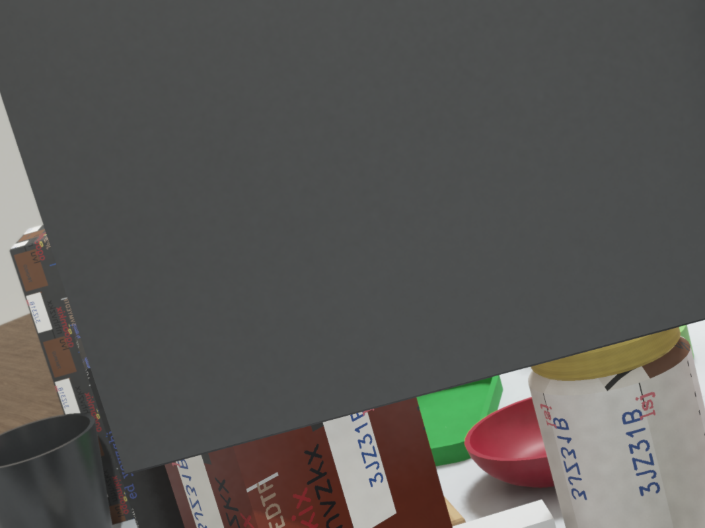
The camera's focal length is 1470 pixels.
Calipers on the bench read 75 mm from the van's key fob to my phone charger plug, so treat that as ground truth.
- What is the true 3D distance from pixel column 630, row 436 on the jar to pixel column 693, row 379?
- 44 mm
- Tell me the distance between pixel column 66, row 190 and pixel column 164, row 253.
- 42 mm
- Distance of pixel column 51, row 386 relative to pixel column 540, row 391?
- 3740 mm
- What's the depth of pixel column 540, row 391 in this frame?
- 682 mm
